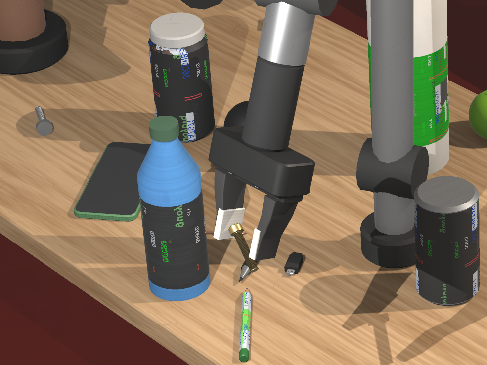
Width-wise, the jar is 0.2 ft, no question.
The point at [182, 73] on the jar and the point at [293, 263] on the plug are 0.9 ft apart.
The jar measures 0.2 ft across.
